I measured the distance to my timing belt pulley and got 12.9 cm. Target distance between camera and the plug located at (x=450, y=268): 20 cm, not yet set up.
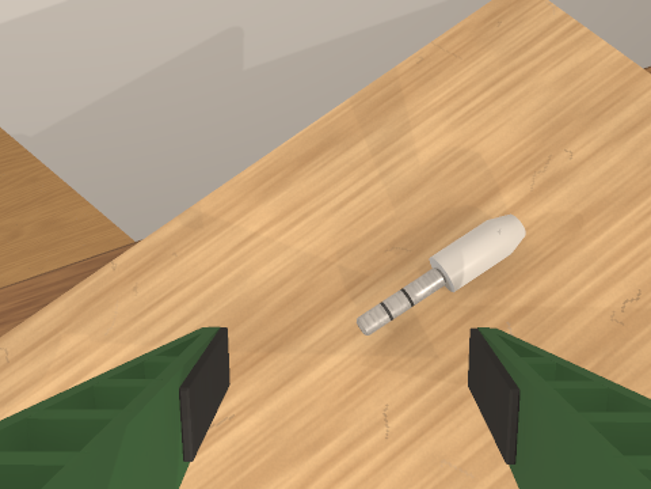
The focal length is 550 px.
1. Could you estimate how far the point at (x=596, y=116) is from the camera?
About 18.7 cm
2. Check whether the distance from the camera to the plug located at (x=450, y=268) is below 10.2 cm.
No
